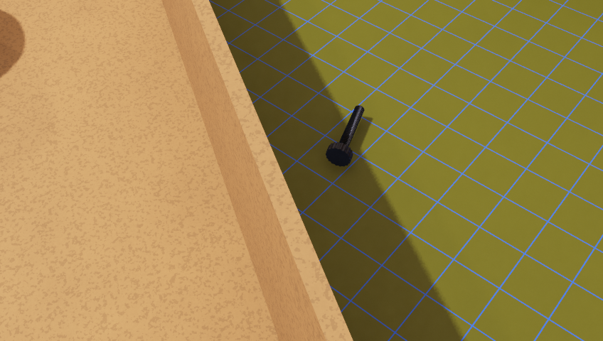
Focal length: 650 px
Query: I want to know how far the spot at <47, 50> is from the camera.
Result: 0.281 m from the camera.
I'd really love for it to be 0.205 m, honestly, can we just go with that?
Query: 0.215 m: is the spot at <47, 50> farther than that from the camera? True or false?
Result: true
